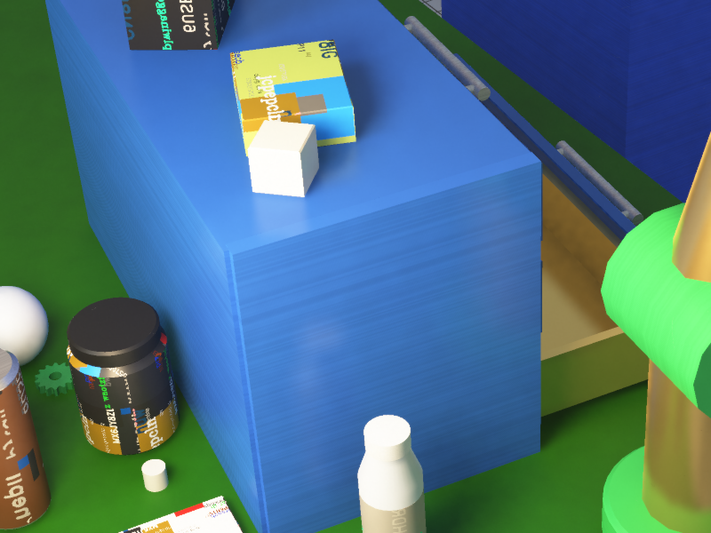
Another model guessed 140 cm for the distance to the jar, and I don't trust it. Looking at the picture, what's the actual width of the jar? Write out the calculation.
Depth ≈ 122.0 cm
Edges: (74, 385), (170, 367)
Span in the image = √((170 - 74)² + (385 - 367)²) = 98 px
Focal length ≈ 1650 px
Actual span = depth × span in the image / focal length = 122.0 × 98 / 1650 = 7.2 cm
